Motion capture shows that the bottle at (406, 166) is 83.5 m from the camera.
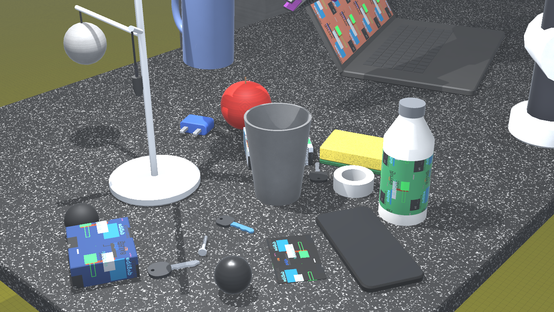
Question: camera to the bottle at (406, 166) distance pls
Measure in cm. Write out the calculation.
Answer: 83.5 m can't be right, so I'll go by the picture.
Physical span ≈ 5.8 cm
Edge pixels: (381, 159), (431, 164)
Span in pixels = √((431 - 381)² + (164 - 159)²) = 50 px
Focal length ≈ 710 px
Depth = focal length × physical span / span in pixels = 710 × 5.8 / 50 = 82.4 cm
